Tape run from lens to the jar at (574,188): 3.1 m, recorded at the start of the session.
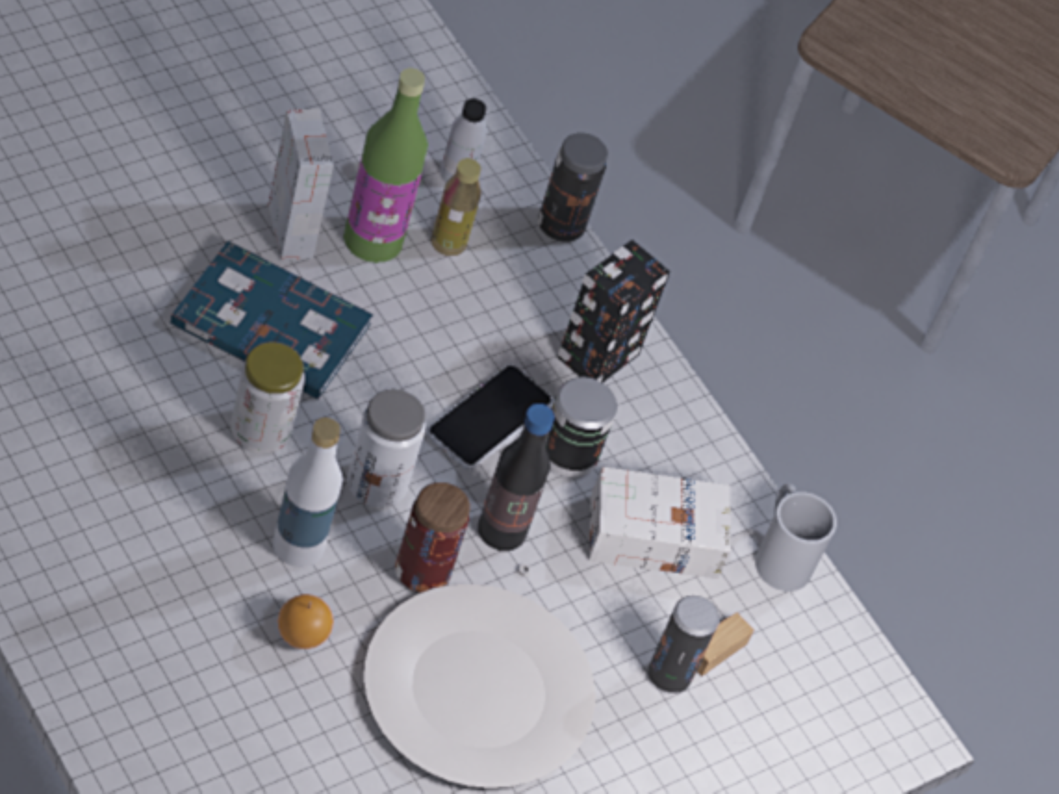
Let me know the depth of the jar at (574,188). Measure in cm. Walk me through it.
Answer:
Depth ≈ 310.0 cm (your figure)
Answer: 310.0 cm
